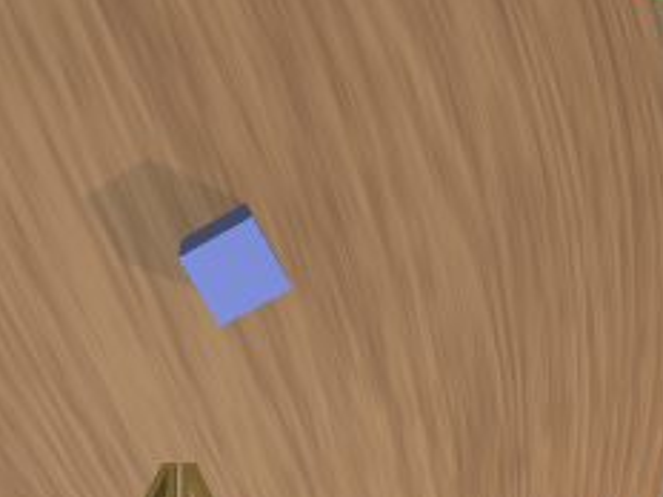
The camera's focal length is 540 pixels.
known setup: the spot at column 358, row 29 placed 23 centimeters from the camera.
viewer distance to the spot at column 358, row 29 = 23 centimeters
